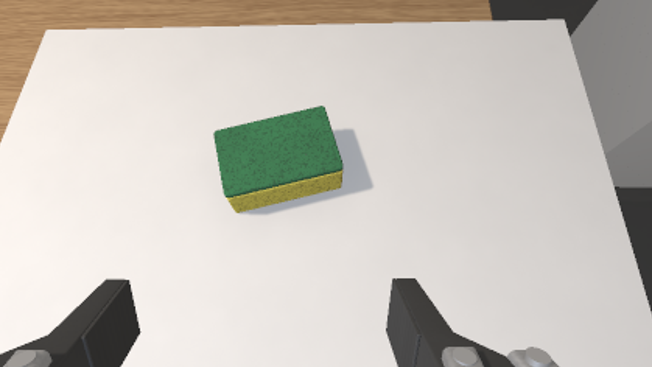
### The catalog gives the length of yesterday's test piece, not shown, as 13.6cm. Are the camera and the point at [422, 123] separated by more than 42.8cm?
no

